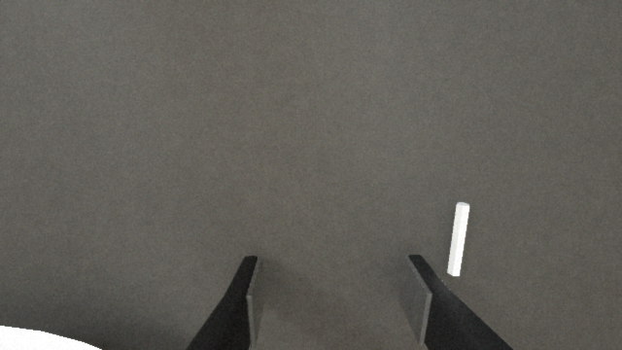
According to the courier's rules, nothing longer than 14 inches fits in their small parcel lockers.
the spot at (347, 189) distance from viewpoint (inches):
4
